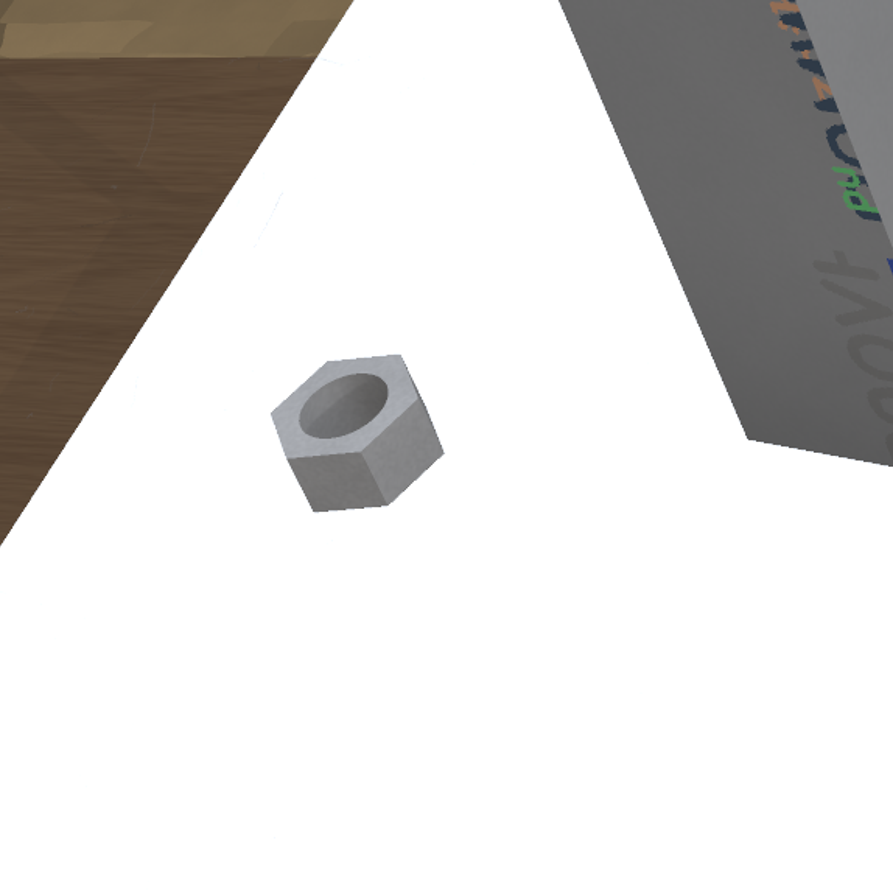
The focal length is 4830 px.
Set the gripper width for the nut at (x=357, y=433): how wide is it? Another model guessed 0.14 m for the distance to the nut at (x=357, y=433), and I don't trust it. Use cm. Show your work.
Depth ≈ 63.7 cm
Edges: (290, 466), (423, 401)
Apparent span = sqrt((423 - 290)^2 + (466 - 401)^2) = 148 px
True span = depth * apparent span / focal length = 63.7 * 148 / 4830 = 2.0 cm
